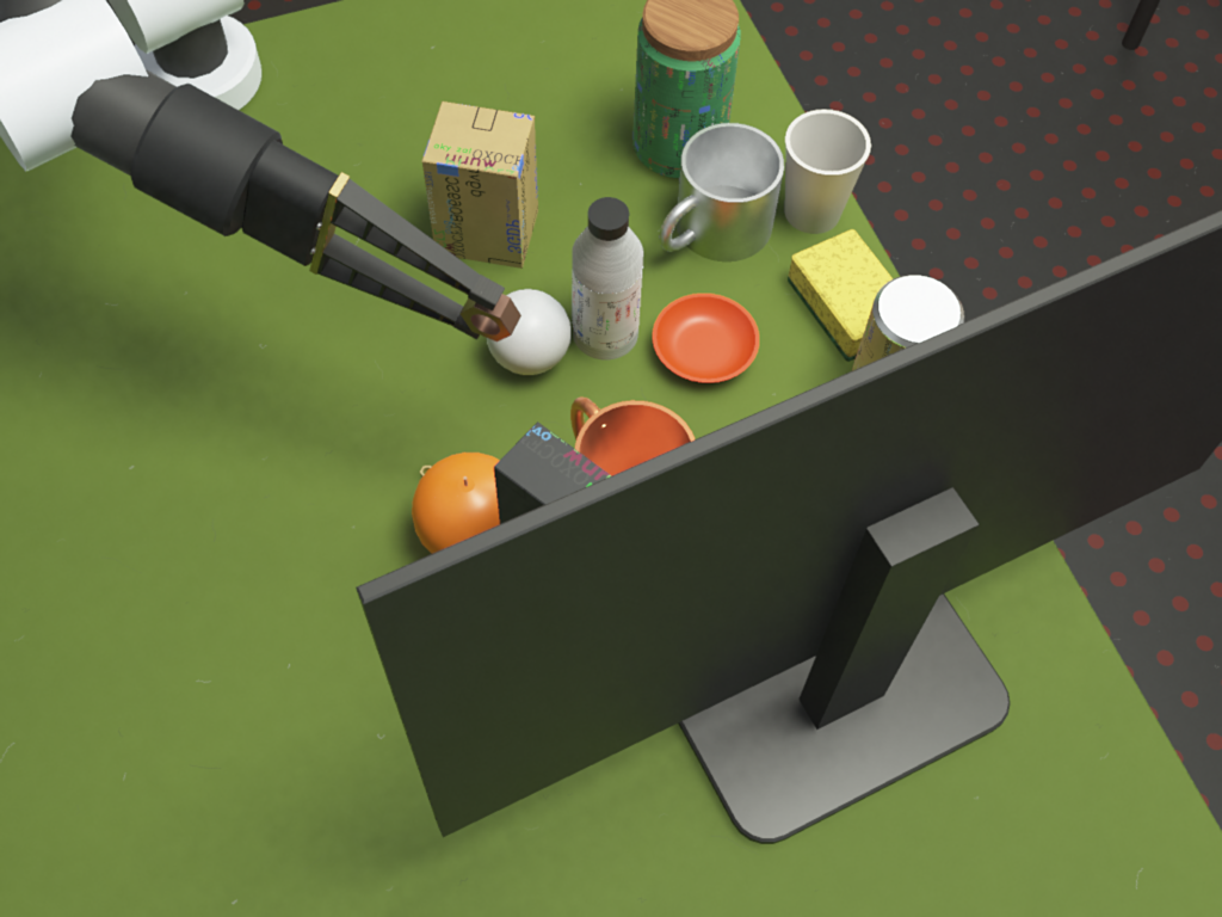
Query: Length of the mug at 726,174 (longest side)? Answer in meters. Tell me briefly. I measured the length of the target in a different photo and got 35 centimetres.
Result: 0.112m end to end.
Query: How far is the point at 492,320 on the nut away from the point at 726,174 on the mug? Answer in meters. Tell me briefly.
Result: ~0.363m
